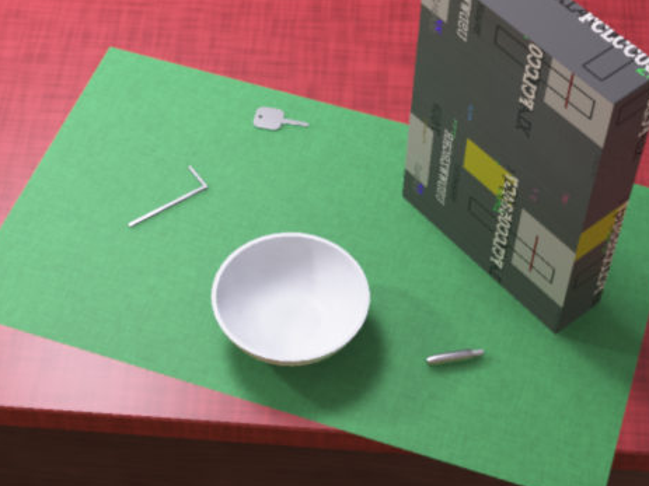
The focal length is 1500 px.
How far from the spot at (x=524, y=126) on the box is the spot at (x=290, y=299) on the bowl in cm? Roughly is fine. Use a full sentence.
In the real scene, the spot at (x=290, y=299) on the bowl and the spot at (x=524, y=126) on the box are separated by 27 cm, point to point.
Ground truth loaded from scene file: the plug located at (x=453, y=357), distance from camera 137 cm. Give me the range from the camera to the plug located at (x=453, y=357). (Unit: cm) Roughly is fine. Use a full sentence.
The depth of the plug located at (x=453, y=357) is 137 cm.
